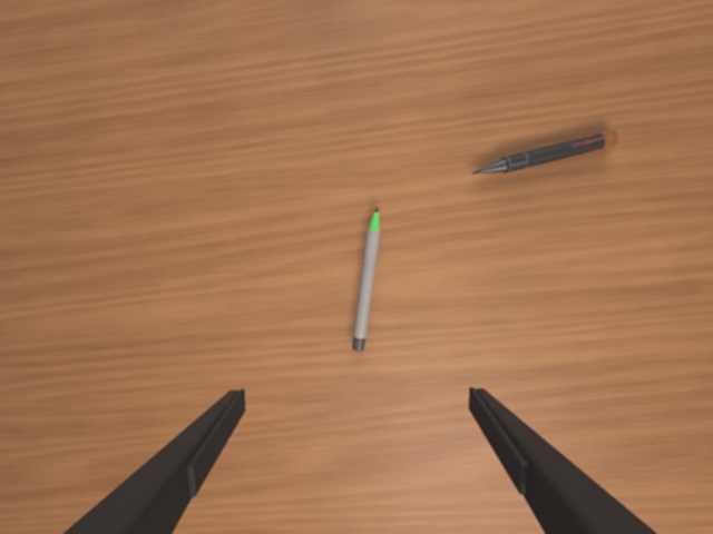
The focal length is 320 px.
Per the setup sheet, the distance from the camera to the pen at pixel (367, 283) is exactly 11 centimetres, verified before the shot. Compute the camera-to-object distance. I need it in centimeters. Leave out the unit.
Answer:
11
